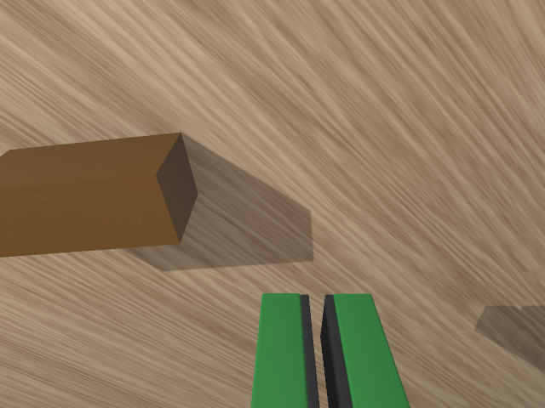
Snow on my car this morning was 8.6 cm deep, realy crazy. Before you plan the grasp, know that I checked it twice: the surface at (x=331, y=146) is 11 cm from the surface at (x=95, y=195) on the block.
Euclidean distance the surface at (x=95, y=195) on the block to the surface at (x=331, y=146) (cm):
11
